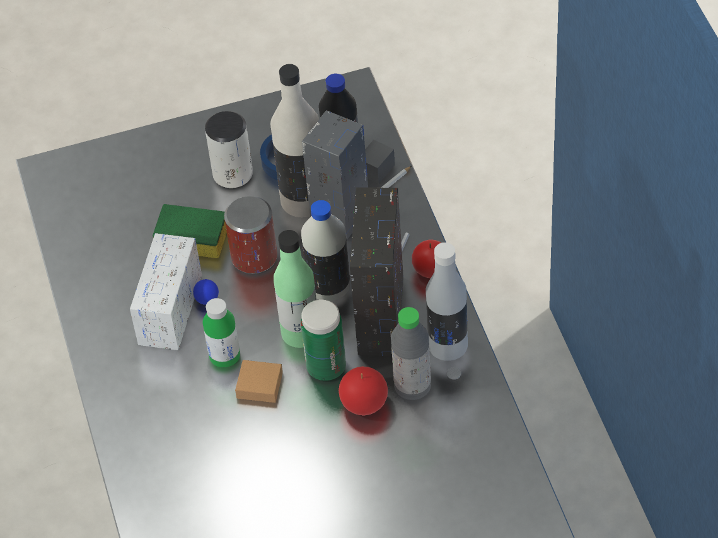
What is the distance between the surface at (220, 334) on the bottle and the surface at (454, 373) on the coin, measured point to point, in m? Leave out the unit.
0.36

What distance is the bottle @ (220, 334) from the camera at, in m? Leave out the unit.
3.11

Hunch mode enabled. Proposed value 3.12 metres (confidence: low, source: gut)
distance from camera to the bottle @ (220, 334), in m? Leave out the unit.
3.11

